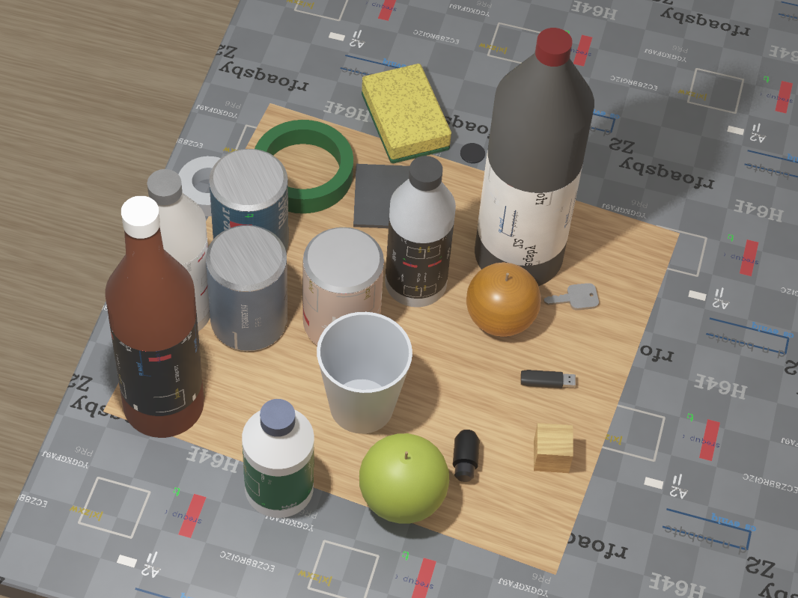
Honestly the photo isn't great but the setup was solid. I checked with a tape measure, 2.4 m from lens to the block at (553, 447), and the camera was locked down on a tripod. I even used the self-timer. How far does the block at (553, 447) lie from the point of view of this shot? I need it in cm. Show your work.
Depth = 240.0 cm (your figure)
So the depth is 240.0 cm.
